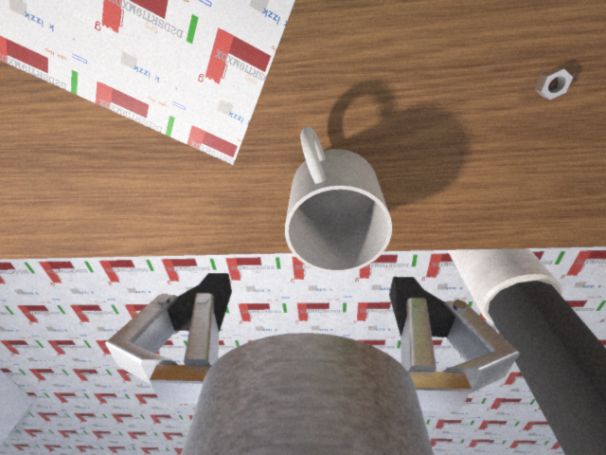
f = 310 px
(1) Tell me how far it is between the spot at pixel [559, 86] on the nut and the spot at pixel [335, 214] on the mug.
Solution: 21.4 cm
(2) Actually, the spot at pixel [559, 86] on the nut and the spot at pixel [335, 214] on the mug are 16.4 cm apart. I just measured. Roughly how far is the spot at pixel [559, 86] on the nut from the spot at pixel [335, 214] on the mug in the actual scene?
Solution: 16.4 cm
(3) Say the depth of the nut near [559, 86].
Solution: 18.9 cm
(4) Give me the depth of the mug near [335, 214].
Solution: 25.1 cm
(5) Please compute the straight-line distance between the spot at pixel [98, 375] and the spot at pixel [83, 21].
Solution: 176.4 cm
